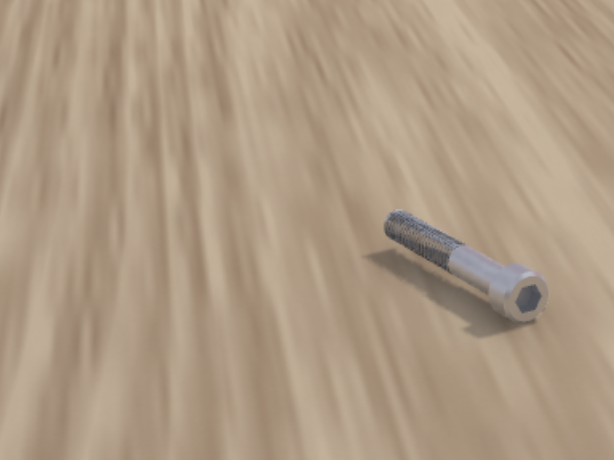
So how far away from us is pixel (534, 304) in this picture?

About 33.2 centimetres.

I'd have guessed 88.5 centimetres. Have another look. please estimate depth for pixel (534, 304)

About 33.2 centimetres.

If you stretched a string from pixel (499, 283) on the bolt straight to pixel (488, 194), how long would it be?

About 6.7 centimetres.

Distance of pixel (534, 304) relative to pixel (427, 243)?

About 2.9 centimetres.

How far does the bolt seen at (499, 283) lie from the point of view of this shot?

About 33 centimetres.

